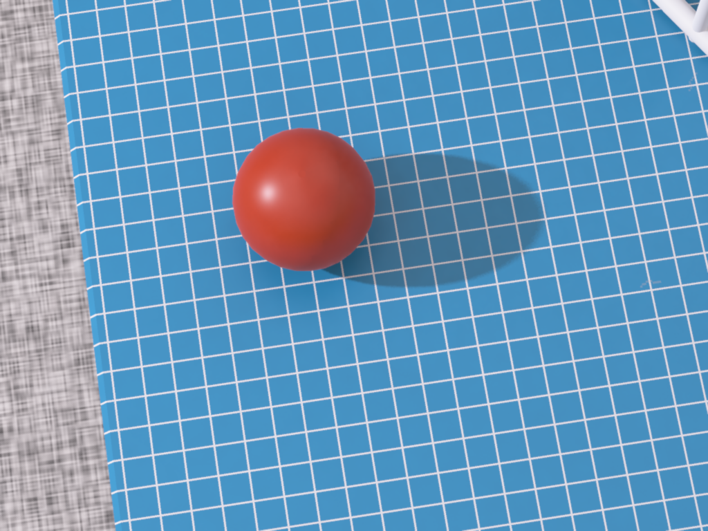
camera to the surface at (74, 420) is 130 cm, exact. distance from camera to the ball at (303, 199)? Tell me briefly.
The camera is 51.6 cm from the ball at (303, 199).
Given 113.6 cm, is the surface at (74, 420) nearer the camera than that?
No.
